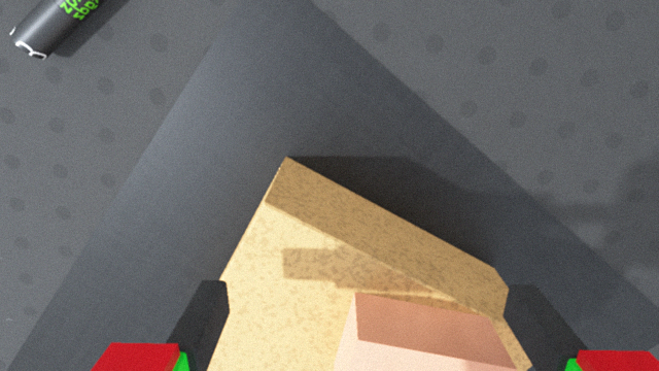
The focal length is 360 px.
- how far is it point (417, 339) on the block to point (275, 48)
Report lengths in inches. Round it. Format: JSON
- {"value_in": 5}
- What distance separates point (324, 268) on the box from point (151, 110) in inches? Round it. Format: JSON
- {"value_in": 4}
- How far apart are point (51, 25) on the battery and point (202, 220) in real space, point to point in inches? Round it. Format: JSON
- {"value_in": 4}
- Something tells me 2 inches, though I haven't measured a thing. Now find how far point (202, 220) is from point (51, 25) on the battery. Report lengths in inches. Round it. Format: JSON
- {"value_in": 4}
